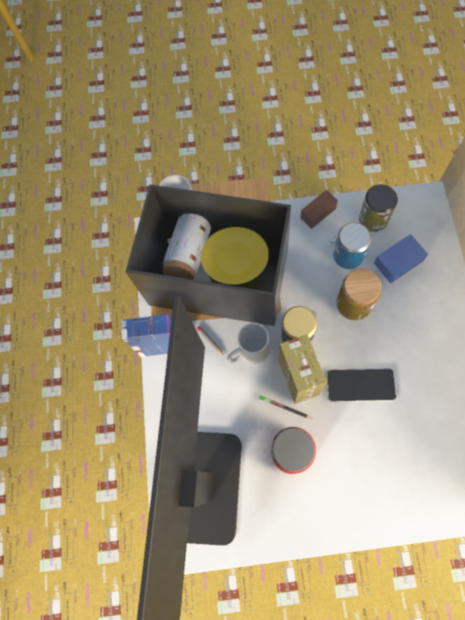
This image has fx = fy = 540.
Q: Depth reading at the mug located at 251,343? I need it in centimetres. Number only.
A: 124.2
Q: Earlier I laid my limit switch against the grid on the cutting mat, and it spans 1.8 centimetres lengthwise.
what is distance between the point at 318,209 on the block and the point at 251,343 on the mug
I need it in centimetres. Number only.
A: 36
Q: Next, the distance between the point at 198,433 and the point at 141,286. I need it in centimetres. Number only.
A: 34
